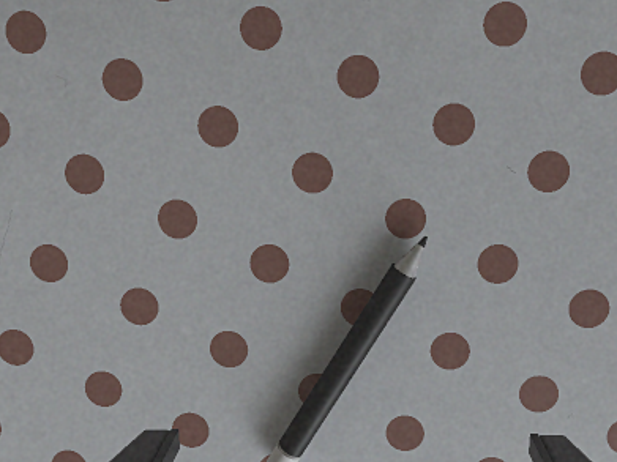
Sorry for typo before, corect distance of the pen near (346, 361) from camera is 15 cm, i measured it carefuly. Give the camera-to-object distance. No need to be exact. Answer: 15 cm
